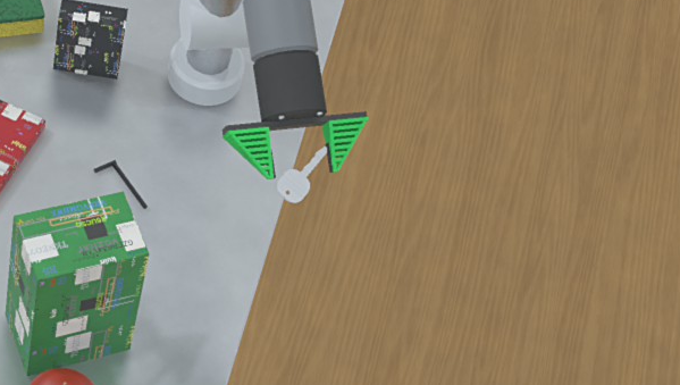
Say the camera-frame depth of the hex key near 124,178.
172 centimetres
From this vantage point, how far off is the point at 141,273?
151 centimetres
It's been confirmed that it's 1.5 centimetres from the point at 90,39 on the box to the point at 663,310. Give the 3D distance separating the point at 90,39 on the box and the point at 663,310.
1.5 centimetres can't be right. It looks like about 138 centimetres.
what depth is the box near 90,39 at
175 centimetres
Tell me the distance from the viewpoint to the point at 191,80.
178 centimetres
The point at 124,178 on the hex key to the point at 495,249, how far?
121 centimetres
